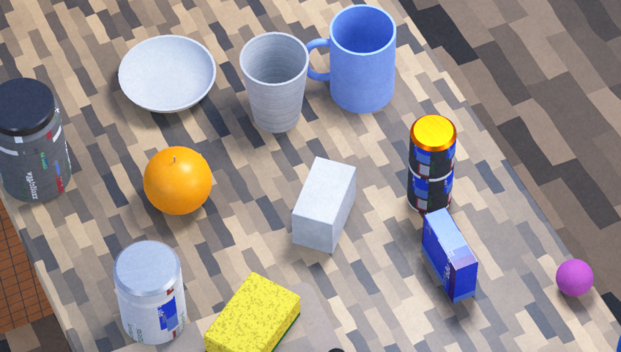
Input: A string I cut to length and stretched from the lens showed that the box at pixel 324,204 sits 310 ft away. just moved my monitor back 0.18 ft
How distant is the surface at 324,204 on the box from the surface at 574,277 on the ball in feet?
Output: 1 ft
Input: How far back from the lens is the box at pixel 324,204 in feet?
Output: I think there's been a mix-up: it looks like 7 ft, not 310 ft.
